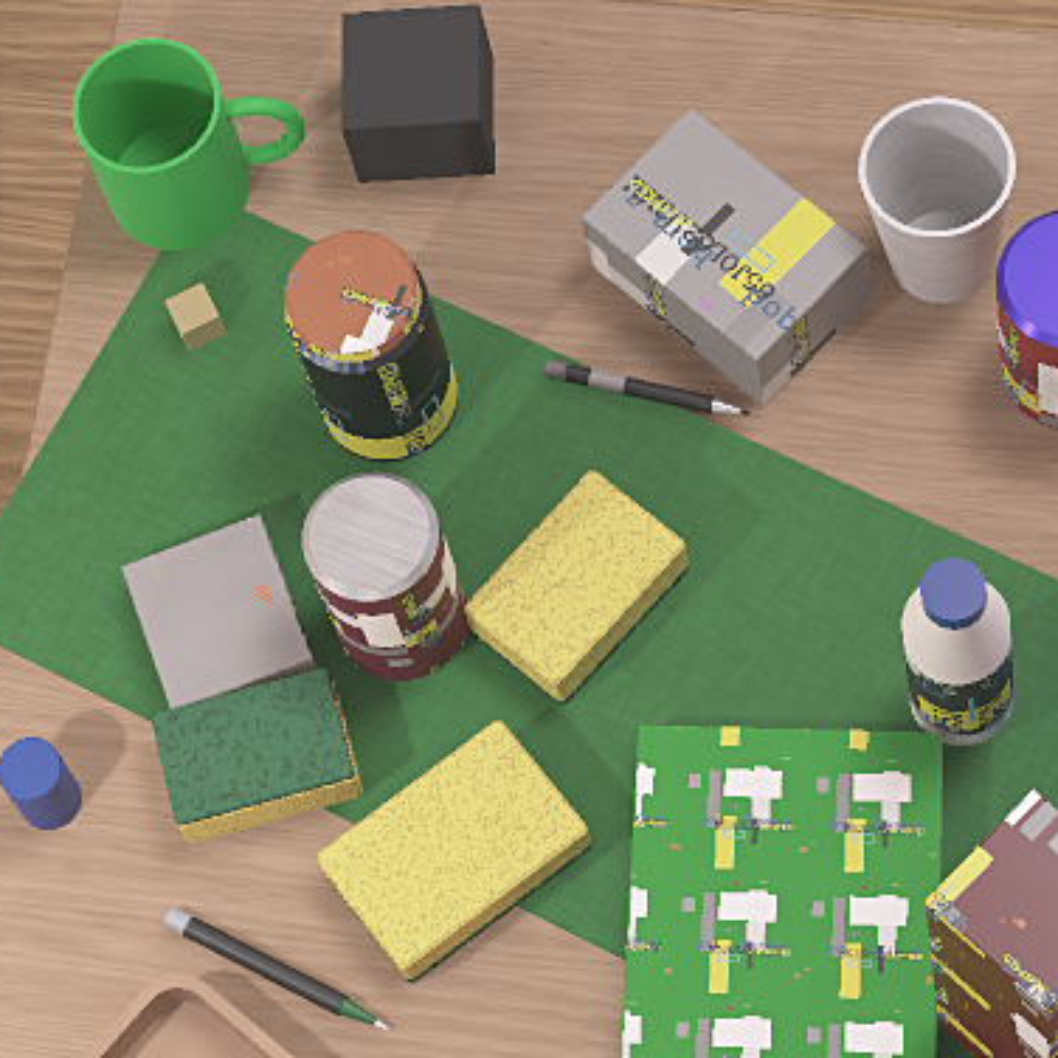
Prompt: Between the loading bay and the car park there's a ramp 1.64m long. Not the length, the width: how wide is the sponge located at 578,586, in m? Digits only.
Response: 0.07

